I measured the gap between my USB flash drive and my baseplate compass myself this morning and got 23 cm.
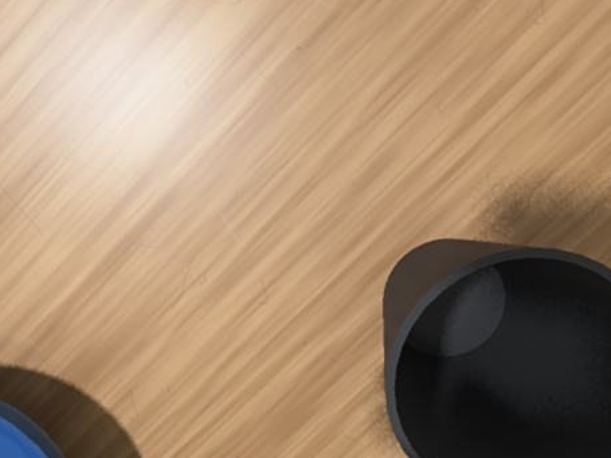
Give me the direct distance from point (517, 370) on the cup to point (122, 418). about 19.3 cm
